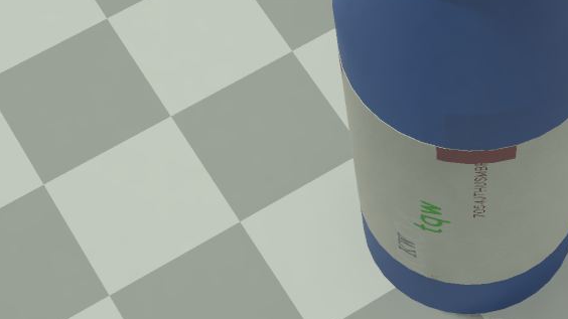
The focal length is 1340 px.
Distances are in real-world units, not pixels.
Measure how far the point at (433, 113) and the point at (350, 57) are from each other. It's about 0.016 metres.
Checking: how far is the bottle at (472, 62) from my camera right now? Roughly 0.187 metres.
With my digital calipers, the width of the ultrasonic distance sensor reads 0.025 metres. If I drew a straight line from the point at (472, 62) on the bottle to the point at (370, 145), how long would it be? About 0.036 metres apart.
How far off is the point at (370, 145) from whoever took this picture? I'd estimate 0.219 metres.
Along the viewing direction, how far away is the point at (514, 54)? 0.186 metres, roughly.
